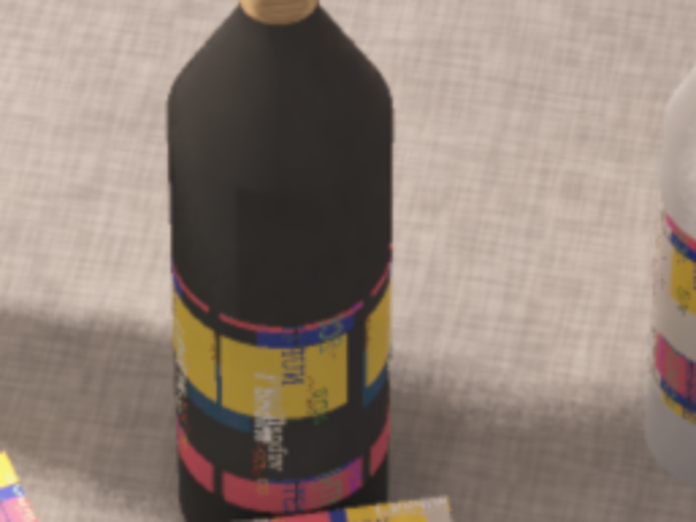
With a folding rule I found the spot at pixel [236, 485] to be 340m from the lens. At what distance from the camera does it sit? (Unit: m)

I think there's been a mix-up: it looks like 2.21m, not 340m.

